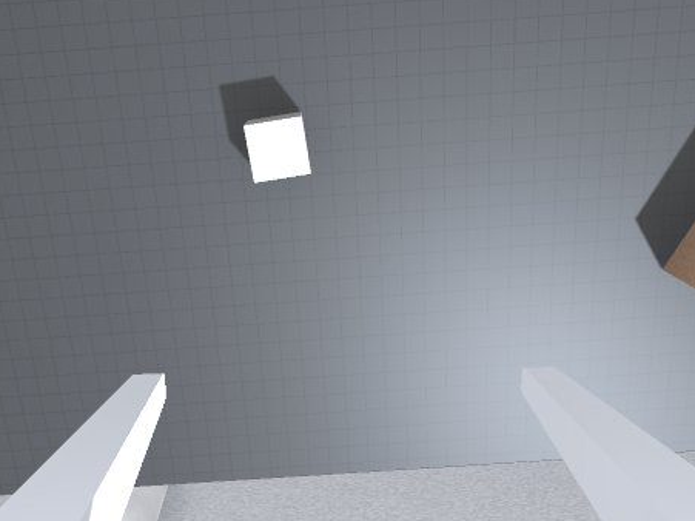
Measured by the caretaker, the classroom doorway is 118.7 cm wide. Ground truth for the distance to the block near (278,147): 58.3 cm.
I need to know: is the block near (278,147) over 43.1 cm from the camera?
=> Yes.
